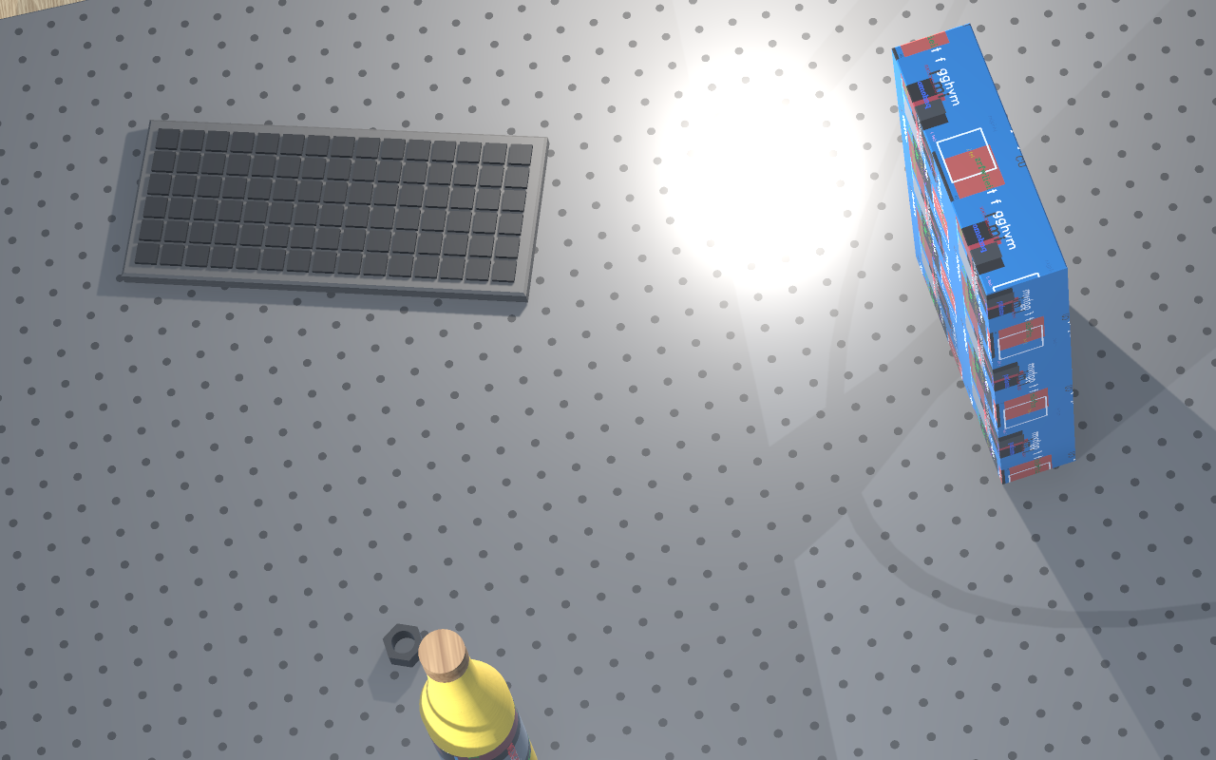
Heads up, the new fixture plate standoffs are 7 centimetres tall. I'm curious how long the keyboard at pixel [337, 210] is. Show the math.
Distance ≈ 291.5 cm
Edges: (135, 199), (539, 219)
Size in pixels = √((539 - 135)² + (219 - 199)²) = 404 px
Focal length ≈ 3990 px
True size = distance × size in pixels / focal length = 291.5 × 404 / 3990 = 29.5 cm
